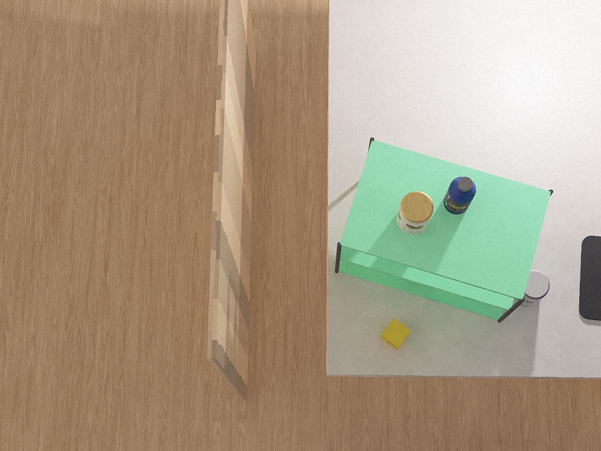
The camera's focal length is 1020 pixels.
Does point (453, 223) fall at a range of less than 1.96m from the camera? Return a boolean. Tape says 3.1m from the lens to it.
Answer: False
